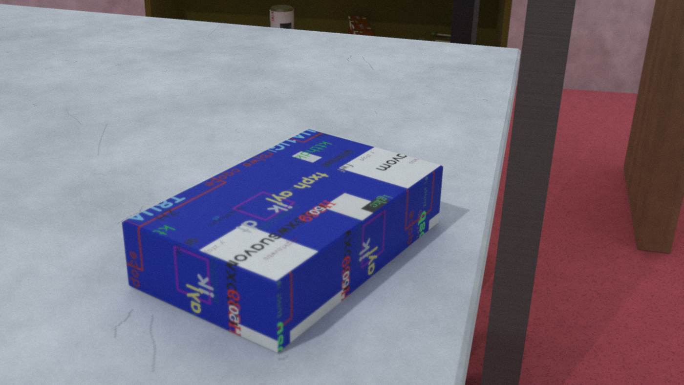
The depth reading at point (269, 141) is 0.436 m.
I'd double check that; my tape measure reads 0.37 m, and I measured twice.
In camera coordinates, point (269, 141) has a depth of 0.37 m.
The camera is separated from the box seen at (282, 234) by 0.242 m.
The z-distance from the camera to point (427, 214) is 0.291 m.
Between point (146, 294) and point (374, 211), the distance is 0.077 m.
